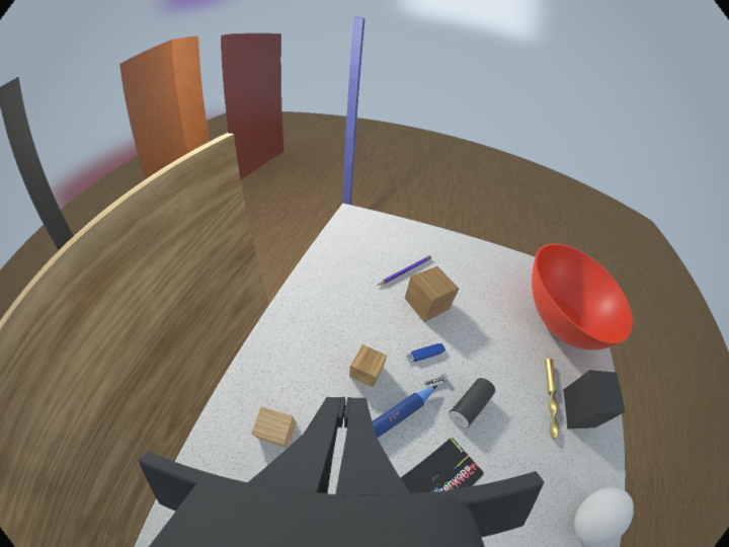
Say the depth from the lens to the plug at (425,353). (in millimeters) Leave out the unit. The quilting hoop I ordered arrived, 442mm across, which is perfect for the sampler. 291
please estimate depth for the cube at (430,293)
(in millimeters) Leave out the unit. 306
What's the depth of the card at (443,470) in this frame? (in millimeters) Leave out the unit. 205
